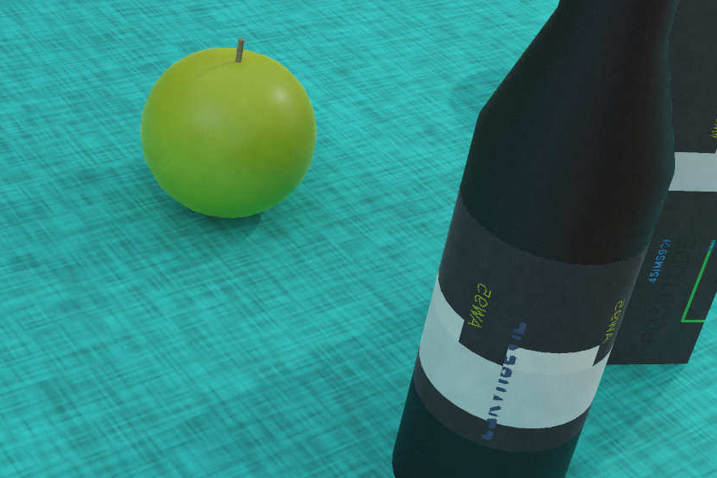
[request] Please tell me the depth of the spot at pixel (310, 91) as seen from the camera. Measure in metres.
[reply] approx. 0.673 m
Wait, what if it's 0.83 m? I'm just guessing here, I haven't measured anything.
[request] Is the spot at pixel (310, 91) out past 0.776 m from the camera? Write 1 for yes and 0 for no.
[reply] 0
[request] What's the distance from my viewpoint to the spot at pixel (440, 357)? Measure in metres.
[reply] approx. 0.418 m
